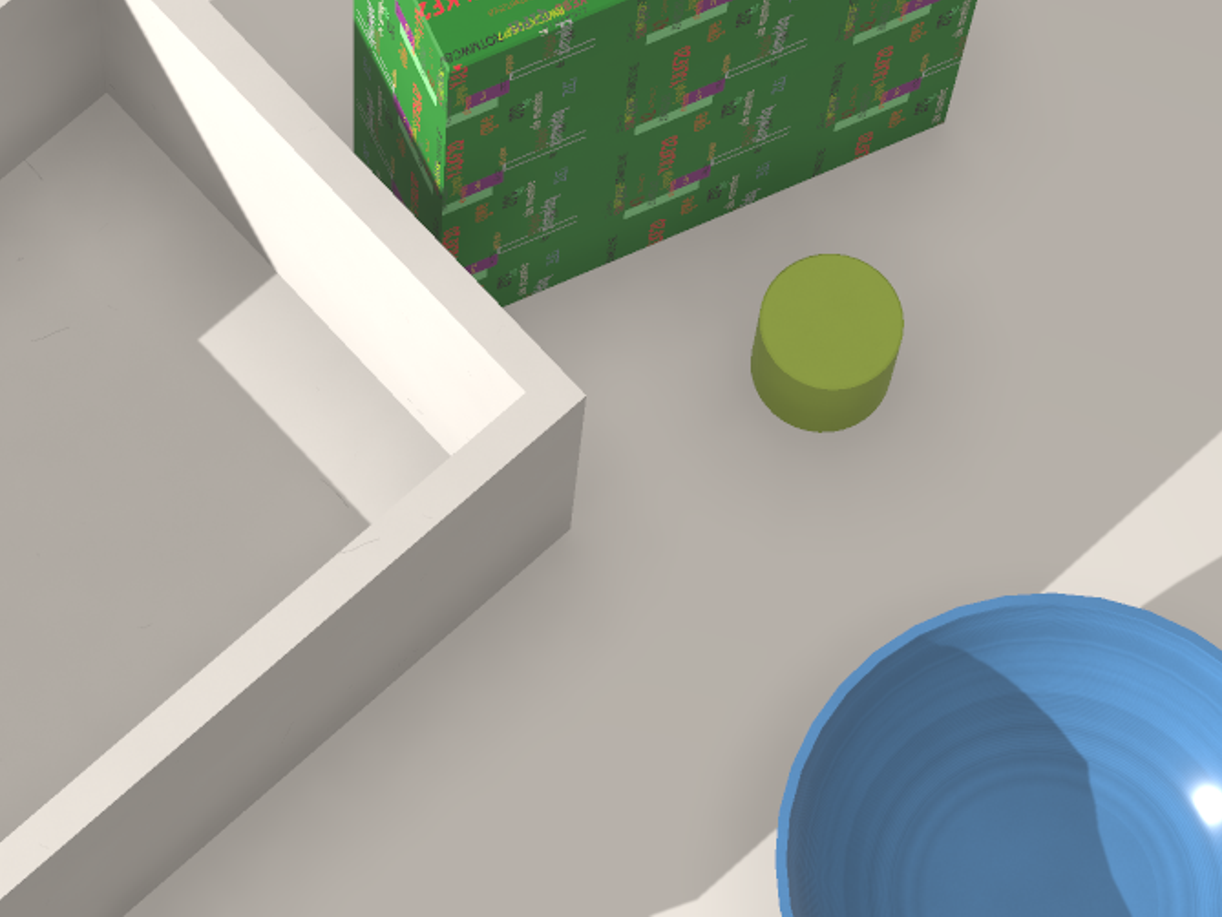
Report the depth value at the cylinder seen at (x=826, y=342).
1.61 m.
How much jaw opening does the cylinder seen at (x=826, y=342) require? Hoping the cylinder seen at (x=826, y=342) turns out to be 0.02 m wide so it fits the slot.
0.04 m.
